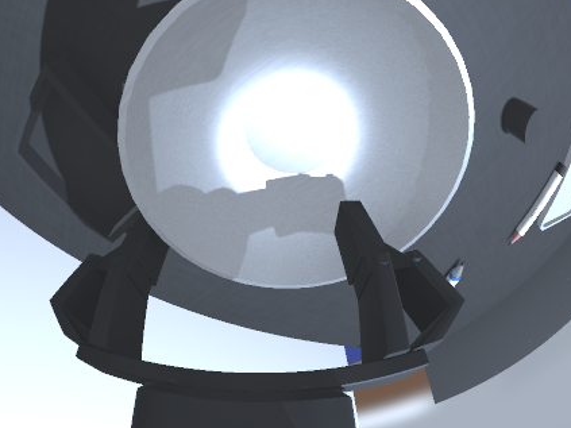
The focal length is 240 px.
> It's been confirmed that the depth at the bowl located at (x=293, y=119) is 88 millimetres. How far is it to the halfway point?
44 millimetres
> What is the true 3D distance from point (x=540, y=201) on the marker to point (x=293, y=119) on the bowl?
251 millimetres
